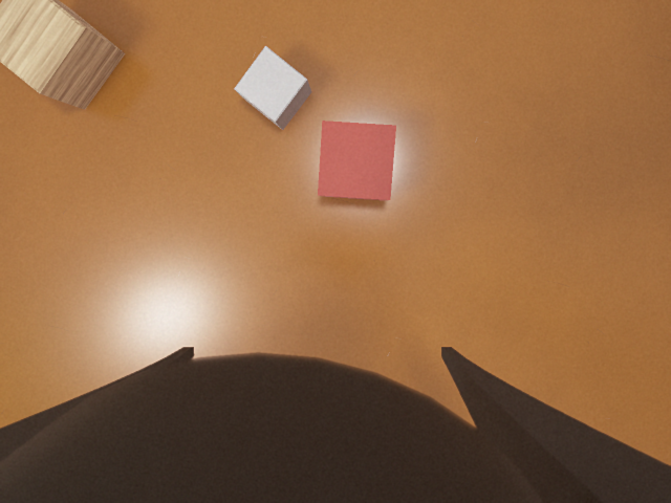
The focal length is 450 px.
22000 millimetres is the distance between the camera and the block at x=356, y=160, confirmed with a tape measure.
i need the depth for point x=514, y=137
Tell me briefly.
The camera is 287 millimetres from point x=514, y=137.
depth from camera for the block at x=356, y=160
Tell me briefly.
About 251 millimetres, going by the photo. Is 22000 millimetres a typo?
